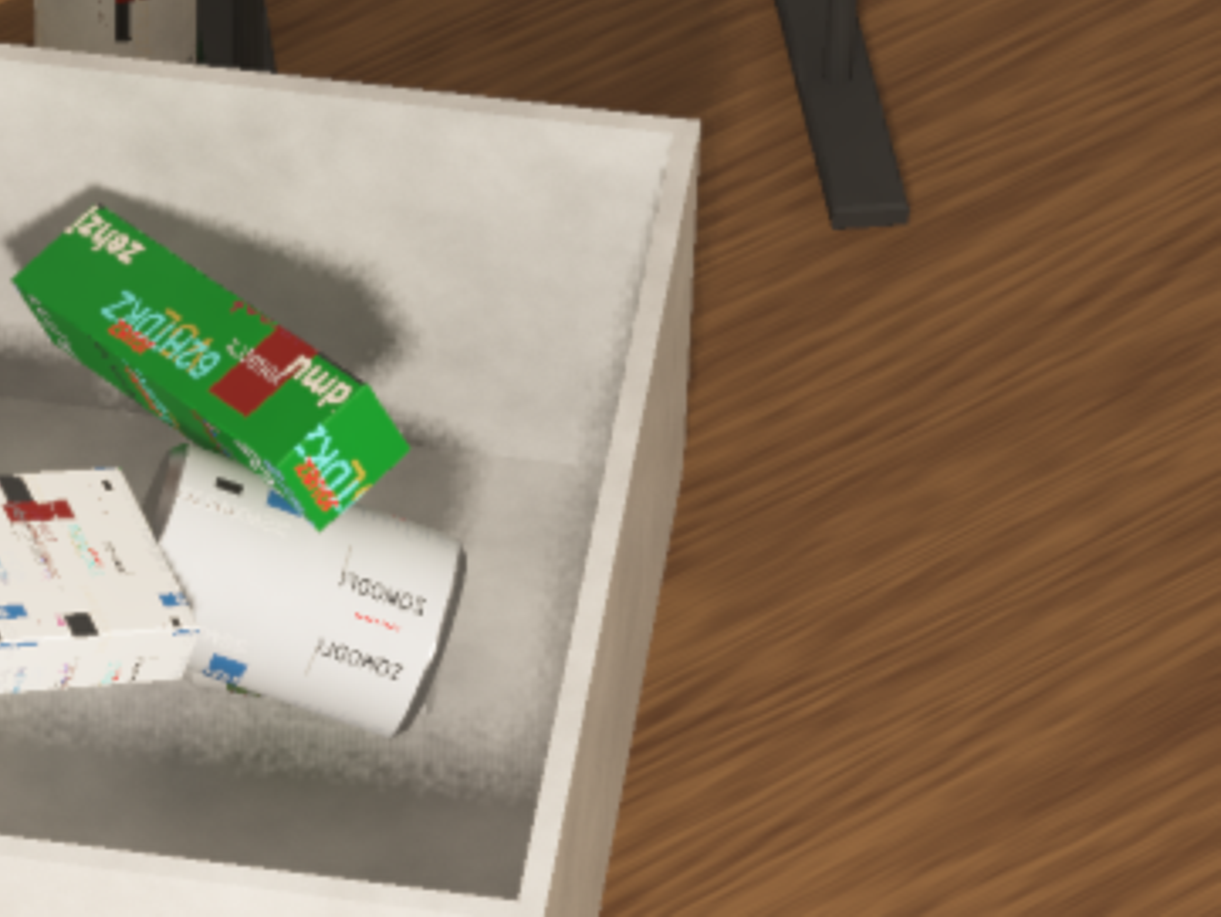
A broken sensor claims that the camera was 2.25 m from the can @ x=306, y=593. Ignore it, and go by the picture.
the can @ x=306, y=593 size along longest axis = 0.1 m
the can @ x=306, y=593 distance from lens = 2.43 m
